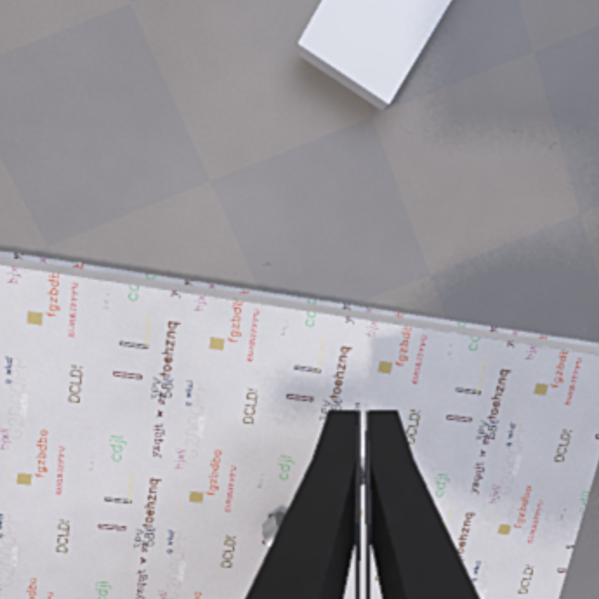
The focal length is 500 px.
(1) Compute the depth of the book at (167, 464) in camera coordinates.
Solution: About 16.8 centimetres.
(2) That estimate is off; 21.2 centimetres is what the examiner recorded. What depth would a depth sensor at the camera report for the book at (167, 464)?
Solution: You said it's 21.2 centimetres.
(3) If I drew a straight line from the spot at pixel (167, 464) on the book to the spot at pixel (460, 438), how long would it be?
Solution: Straight line: 11.9 centimetres.
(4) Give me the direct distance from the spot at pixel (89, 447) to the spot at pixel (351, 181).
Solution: I get 14.7 centimetres.
